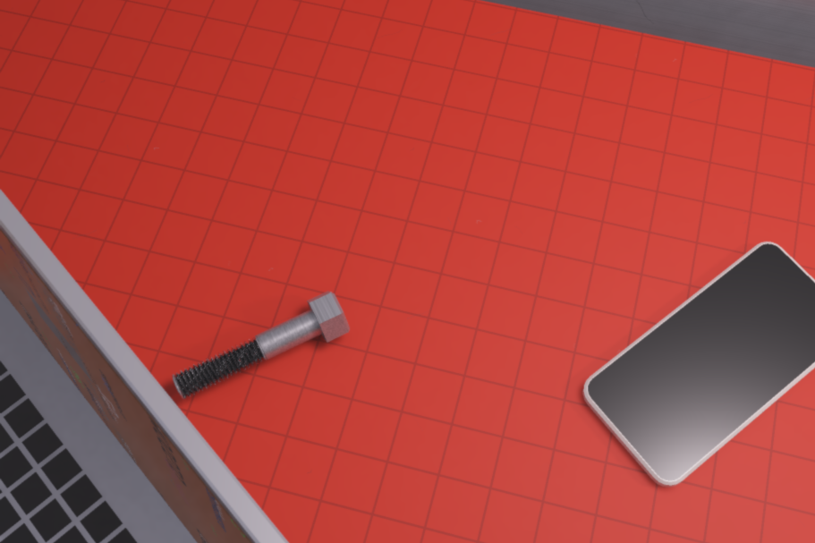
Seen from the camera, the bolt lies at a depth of 23 inches.
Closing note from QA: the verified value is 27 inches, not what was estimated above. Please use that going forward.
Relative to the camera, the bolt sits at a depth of 27 inches.
